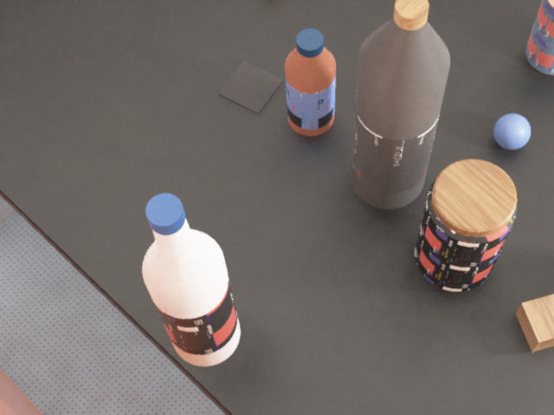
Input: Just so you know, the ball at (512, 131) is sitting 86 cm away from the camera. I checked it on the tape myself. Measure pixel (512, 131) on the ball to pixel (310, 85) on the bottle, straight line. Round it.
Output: I get 20 cm.
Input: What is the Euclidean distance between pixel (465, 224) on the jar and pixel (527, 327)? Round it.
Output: It comes to 14 cm.
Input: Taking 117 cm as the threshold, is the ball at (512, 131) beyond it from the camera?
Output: No
